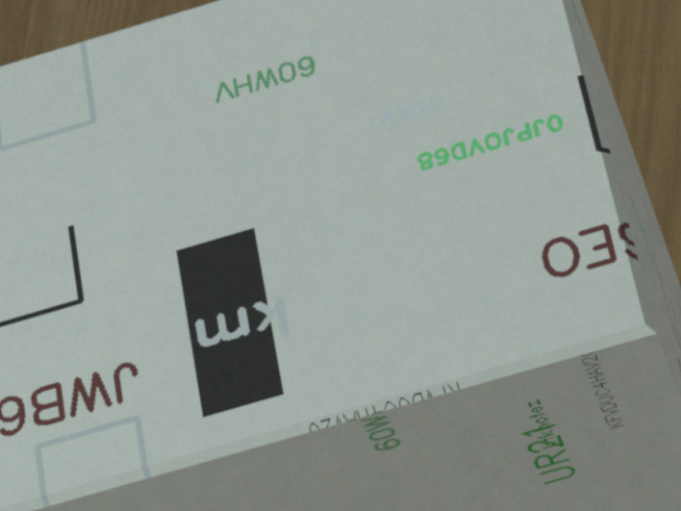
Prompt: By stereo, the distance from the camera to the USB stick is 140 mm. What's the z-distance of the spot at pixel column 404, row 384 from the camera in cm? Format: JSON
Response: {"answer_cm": 31.4}

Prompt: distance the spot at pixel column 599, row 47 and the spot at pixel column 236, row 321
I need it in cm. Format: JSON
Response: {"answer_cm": 39.1}

